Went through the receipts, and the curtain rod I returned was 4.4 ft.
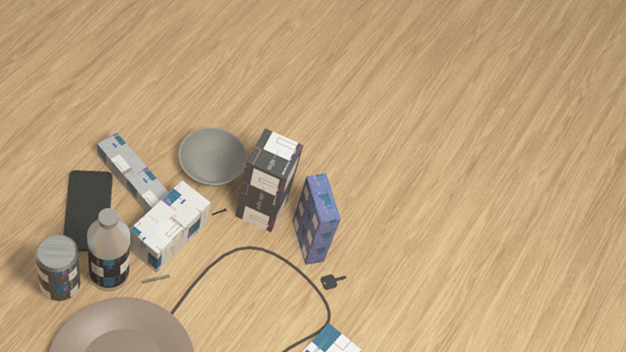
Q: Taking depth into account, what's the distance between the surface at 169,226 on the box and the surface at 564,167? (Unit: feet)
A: The surface at 169,226 on the box and the surface at 564,167 are 2.6 ft apart.
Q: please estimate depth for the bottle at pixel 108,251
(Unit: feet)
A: Relative to the camera, the bottle at pixel 108,251 sits at a depth of 5.1 ft.
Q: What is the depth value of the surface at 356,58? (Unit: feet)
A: The surface at 356,58 sits 6.7 ft from the camera.
